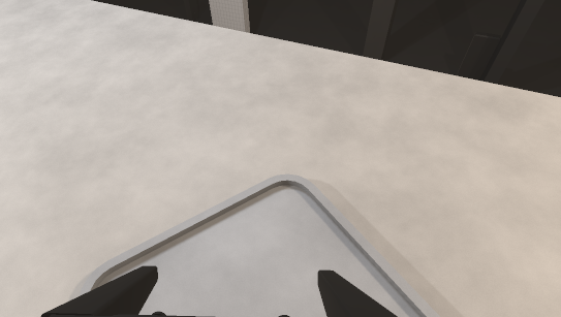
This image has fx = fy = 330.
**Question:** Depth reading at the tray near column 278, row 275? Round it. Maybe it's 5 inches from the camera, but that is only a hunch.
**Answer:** 10 inches

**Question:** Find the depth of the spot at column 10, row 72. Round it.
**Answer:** 19 inches

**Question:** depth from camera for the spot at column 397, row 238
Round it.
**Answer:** 11 inches

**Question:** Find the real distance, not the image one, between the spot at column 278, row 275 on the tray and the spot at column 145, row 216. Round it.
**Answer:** 5 inches

